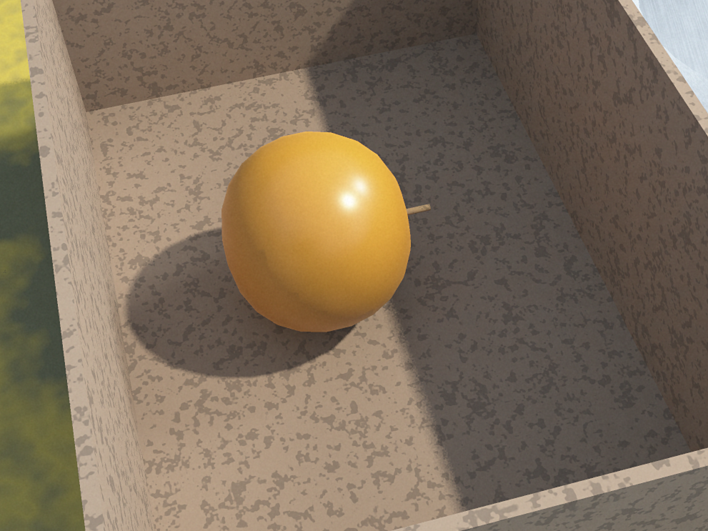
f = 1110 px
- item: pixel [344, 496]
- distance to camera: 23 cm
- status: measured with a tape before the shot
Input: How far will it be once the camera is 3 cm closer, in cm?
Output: 20 cm
